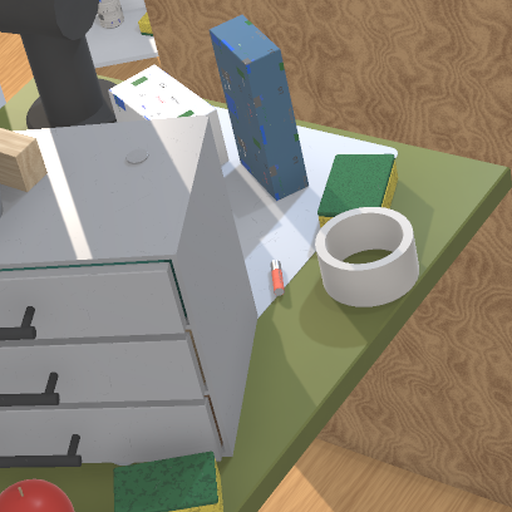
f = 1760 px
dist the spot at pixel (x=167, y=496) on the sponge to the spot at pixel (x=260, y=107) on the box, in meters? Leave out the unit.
0.46
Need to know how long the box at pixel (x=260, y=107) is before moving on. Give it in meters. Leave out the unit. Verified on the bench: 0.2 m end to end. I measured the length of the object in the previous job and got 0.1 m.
0.2
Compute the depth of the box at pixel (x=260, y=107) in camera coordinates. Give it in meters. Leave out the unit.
1.82
